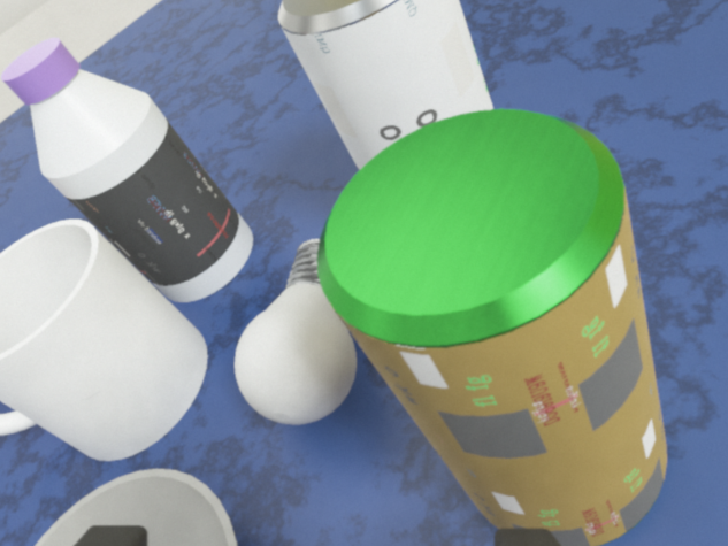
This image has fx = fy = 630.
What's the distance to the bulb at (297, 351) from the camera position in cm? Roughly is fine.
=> I'd say 23 centimetres.
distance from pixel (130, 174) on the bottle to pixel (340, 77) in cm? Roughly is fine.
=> Just about 12 centimetres.
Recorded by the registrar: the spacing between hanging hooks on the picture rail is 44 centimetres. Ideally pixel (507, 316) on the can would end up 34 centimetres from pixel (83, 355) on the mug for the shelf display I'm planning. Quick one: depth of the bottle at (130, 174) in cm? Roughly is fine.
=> About 29 centimetres from the camera.
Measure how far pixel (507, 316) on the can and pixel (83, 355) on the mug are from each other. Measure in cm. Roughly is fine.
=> 20 centimetres or so.
